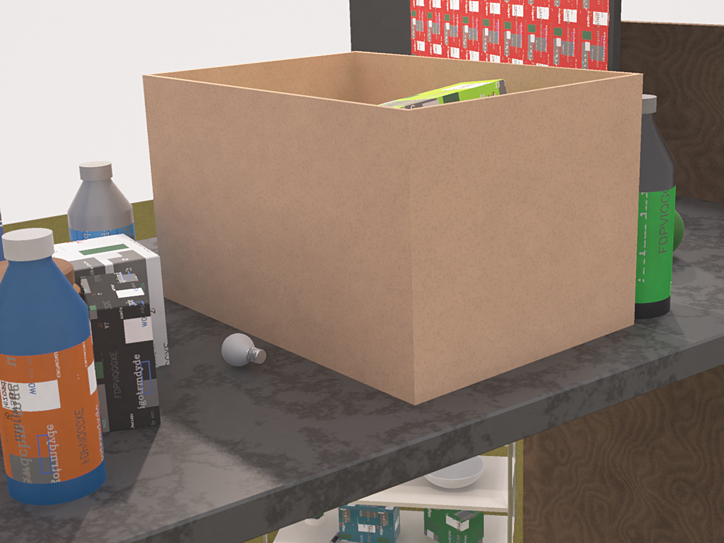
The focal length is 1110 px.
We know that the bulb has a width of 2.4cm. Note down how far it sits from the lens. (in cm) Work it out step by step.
Actual size = 2.4 cm (given)
Edge pixels: (243, 334), (243, 364)
Size in pixels = 364 - 334 = 30 px
Distance from the camera = focal length * actual size / size in pixels = 1110 * 2.4 / 30 = 88.8 cm
